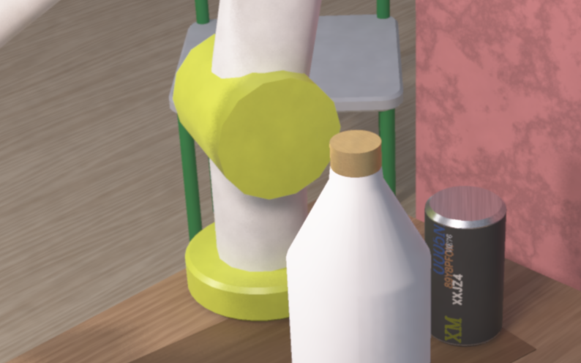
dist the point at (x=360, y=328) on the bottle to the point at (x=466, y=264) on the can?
12 in
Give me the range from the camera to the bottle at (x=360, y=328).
31 in
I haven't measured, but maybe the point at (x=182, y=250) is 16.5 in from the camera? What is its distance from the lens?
114 in
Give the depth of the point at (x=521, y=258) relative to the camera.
55.4 in
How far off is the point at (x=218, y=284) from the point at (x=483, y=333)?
9.1 in
